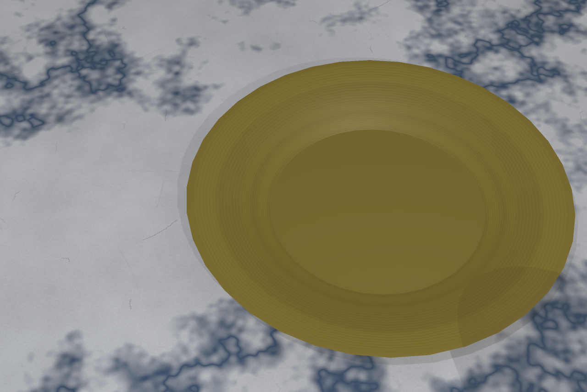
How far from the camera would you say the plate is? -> roughly 41.6 cm
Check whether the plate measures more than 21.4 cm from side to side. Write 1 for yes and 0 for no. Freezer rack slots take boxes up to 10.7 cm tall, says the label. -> 0
